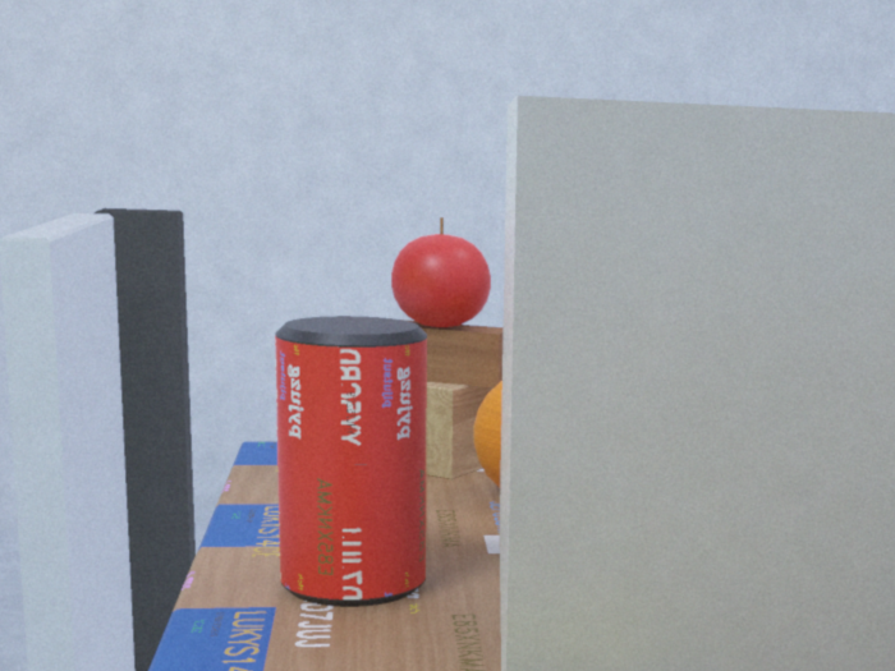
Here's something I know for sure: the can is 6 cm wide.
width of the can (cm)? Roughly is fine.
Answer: 6
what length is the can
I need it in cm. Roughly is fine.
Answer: 12
